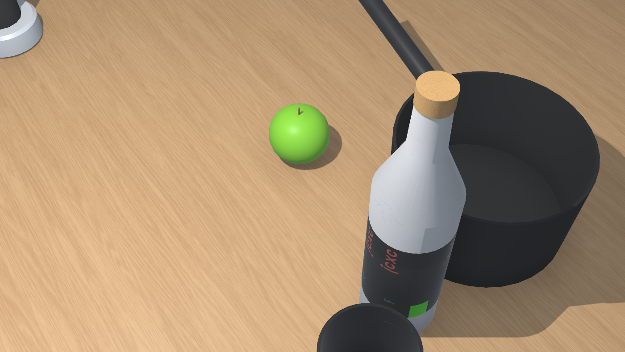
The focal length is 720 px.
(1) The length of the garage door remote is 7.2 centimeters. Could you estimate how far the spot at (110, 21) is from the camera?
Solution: The z-distance from the camera to the spot at (110, 21) is 99.7 centimeters.
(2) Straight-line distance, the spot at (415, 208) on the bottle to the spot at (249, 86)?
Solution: A string stretched from the spot at (415, 208) on the bottle to the spot at (249, 86) would measure 42.5 centimeters.
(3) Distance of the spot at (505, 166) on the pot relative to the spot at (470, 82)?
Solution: The direct distance between the spot at (505, 166) on the pot and the spot at (470, 82) works out to 11.7 centimeters.
